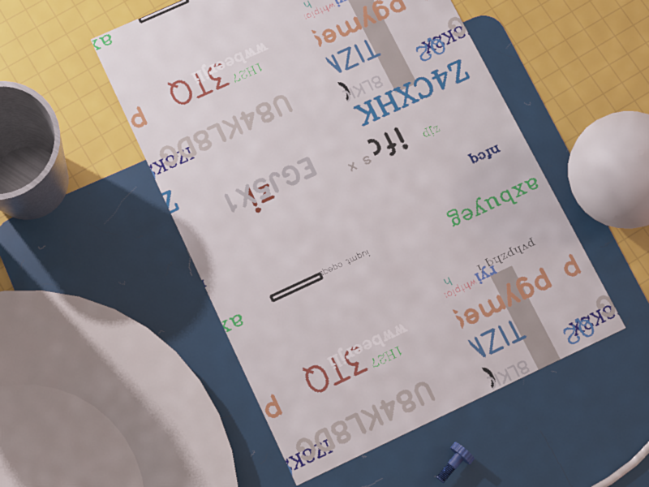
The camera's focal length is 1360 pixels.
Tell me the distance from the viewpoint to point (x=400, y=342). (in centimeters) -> Estimated at 78.5 centimetres.
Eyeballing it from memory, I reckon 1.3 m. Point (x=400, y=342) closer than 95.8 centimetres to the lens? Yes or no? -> yes
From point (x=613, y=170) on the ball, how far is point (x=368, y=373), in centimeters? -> Roughly 17.9 centimetres.
